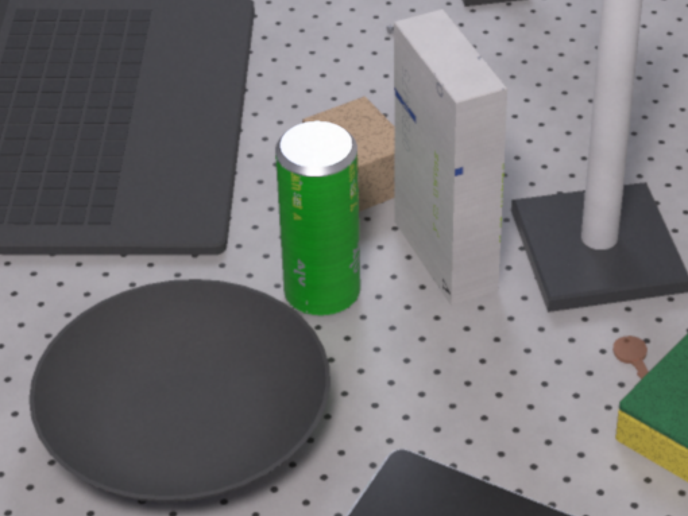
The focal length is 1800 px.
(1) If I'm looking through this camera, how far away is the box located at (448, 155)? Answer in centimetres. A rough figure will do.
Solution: Approx. 115 centimeters.
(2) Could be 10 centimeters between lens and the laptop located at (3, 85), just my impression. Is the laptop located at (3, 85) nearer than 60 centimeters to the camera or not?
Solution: No.
